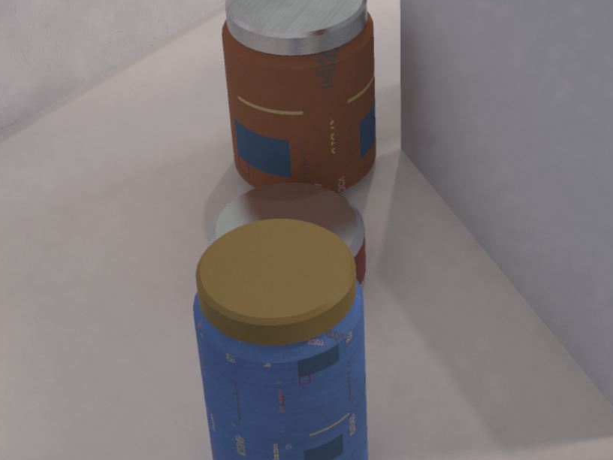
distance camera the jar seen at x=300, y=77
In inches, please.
29.9

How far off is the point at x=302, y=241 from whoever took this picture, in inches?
22.8

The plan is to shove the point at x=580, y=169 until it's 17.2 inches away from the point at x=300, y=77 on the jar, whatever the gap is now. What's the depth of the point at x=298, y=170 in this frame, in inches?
31.5

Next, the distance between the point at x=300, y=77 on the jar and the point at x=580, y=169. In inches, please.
7.2

